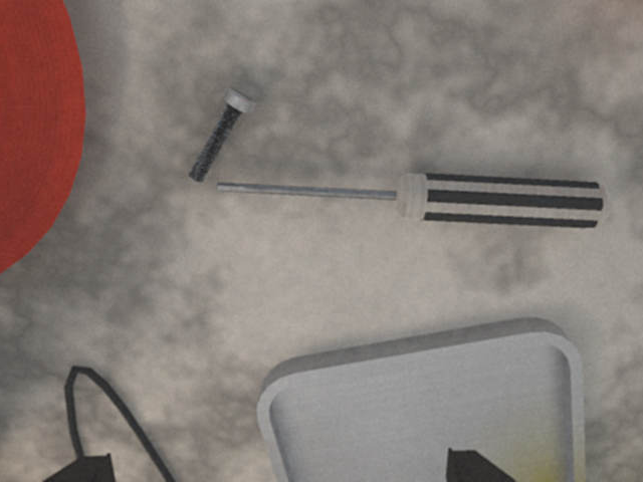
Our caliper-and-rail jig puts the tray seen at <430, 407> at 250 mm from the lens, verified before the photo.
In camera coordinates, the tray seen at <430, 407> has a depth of 250 mm.
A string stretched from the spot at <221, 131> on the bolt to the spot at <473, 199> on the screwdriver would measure 92 mm.
